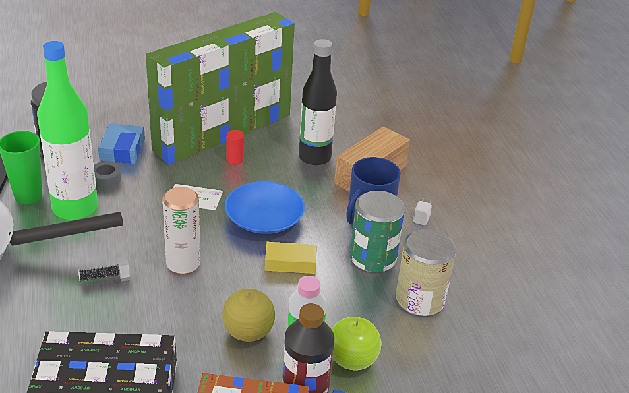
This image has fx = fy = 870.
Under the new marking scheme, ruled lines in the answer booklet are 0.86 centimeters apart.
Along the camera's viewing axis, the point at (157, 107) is 149 centimeters out.
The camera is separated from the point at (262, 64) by 157 centimeters.
